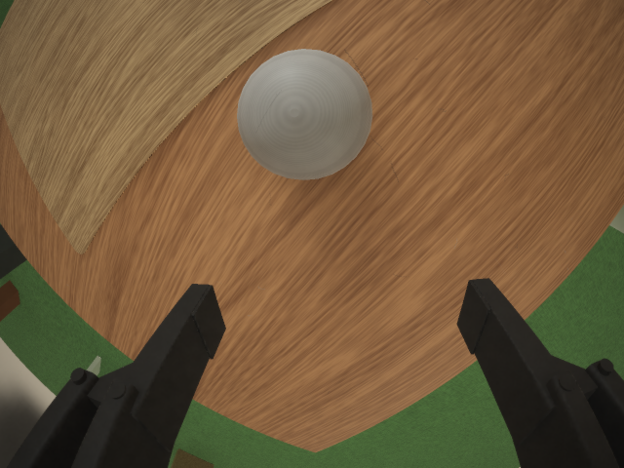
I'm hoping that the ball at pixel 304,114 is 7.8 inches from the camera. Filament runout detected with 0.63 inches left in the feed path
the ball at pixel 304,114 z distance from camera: 4 inches
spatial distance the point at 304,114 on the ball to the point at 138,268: 8.3 inches
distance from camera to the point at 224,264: 8.3 inches
